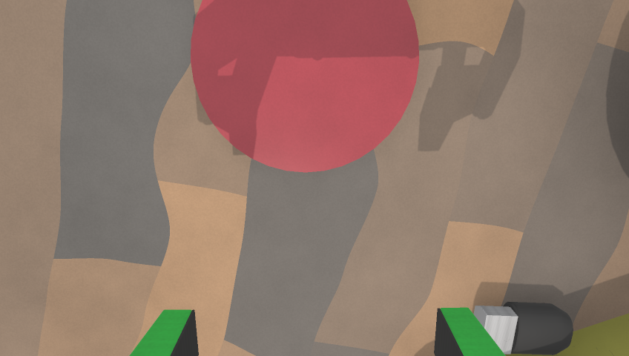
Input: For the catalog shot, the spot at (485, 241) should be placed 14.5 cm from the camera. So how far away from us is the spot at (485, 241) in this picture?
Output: ~20.2 cm
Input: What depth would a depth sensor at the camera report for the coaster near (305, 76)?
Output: ~17.8 cm
